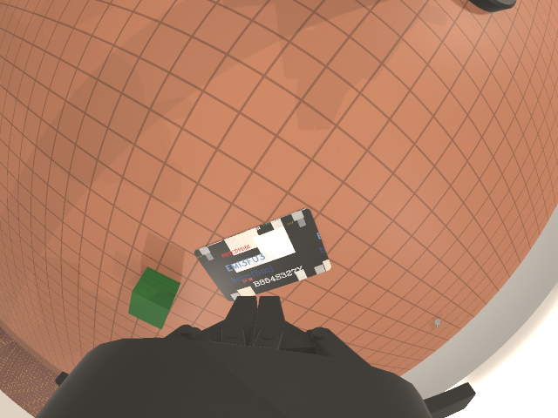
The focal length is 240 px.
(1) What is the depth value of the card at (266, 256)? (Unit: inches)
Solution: 6.3
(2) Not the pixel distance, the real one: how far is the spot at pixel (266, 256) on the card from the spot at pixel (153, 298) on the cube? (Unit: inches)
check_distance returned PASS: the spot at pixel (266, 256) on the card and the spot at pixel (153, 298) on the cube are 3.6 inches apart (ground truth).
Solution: 3.6
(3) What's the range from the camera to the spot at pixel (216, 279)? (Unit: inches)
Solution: 6.9
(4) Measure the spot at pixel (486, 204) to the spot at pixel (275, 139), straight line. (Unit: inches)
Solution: 7.9
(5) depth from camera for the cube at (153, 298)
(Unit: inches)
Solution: 5.9
